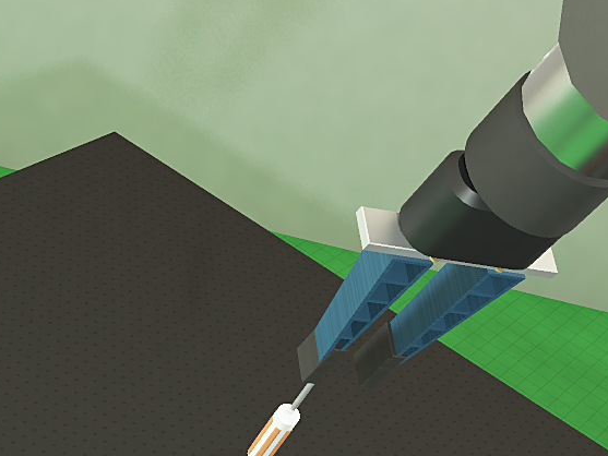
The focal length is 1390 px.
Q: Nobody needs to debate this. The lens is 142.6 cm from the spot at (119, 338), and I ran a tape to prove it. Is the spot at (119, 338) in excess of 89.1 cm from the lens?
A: Yes
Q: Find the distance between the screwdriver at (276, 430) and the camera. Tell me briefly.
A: The distance from the camera to the screwdriver at (276, 430) is 83.4 cm.
